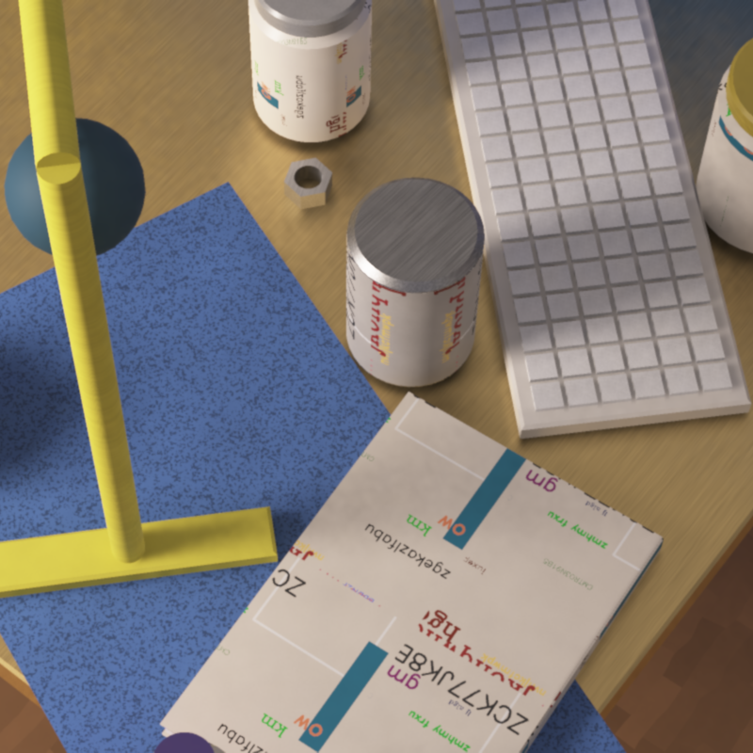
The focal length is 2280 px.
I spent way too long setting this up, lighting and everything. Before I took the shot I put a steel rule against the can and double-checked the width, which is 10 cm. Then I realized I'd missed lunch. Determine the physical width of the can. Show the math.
Physical span ≈ 10.0 cm (as stated)
So the width is 10.0 cm.
